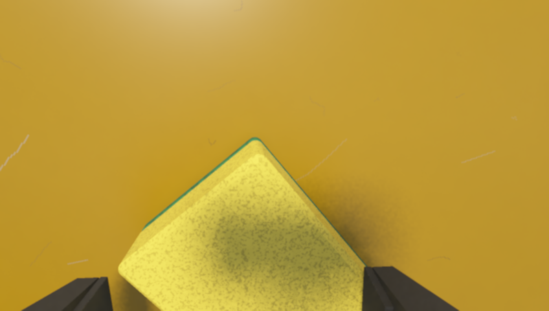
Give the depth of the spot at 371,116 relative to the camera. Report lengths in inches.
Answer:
Its depth is about 4.9 inches.
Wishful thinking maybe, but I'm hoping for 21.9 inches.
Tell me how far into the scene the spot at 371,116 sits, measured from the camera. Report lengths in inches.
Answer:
Maybe 4.9 inches.
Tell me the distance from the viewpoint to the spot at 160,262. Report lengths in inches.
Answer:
Roughly 3.9 inches from the viewpoint.
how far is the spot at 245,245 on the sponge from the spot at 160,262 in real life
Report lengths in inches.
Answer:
~1 inch
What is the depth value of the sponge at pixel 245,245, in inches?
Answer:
That's 3.9 inches.
